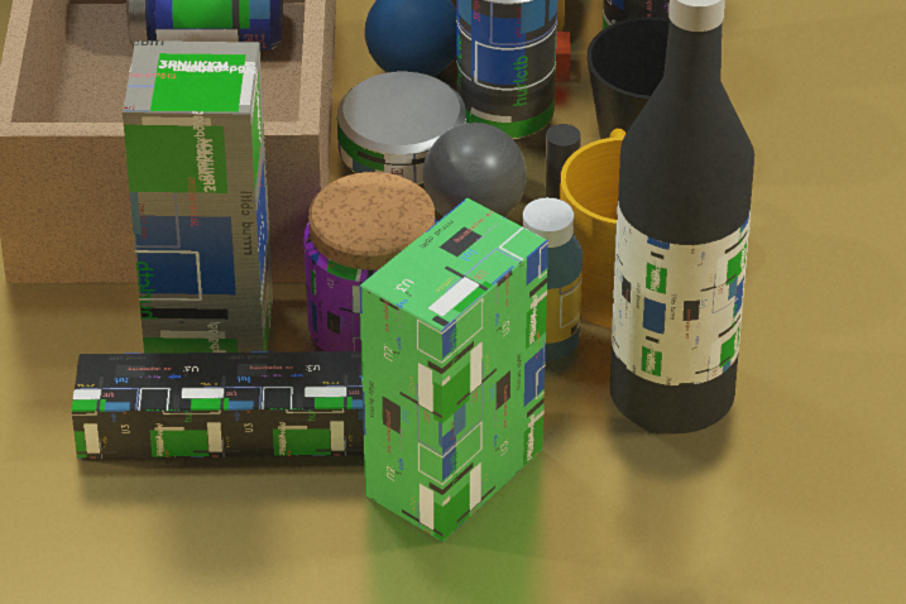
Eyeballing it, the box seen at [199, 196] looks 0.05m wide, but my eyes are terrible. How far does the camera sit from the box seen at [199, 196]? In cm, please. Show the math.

Physical span ≈ 8.0 cm
Endpoints: (131, 200), (267, 193)
Apparent span = √((267 − 131)² + (200 − 193)²) = 136 px
Focal length ≈ 2890 px
Depth = focal length × physical span / apparent span = 2890 × 8.0 / 136 = 170.0 cm
